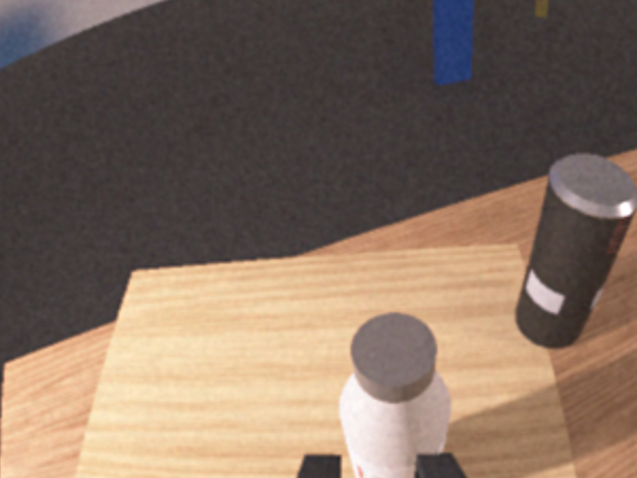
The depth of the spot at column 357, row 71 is 220.4cm.
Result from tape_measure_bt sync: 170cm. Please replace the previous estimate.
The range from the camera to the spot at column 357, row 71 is 170cm.
